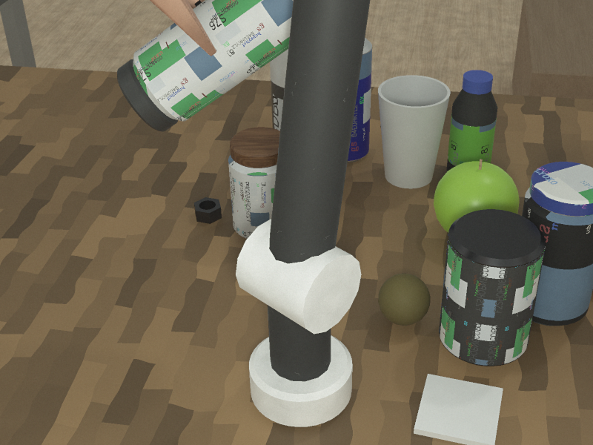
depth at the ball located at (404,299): 73 cm
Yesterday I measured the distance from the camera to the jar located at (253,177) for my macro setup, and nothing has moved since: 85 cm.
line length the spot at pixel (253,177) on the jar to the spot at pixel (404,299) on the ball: 19 cm
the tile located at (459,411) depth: 70 cm
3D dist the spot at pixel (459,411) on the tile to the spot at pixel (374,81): 266 cm
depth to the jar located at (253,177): 85 cm
